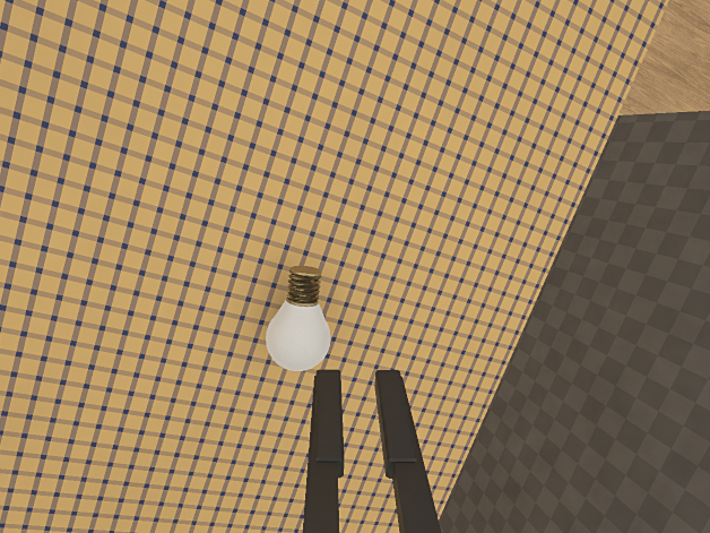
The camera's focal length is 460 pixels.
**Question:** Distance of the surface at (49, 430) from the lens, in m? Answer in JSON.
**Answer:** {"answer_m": 0.226}

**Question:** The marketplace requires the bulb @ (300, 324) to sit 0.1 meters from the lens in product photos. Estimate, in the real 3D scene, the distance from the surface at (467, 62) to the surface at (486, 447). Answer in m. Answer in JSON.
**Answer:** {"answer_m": 0.704}

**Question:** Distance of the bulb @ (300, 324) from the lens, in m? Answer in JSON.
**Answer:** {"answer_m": 0.224}

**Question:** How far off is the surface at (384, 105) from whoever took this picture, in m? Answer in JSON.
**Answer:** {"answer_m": 0.239}

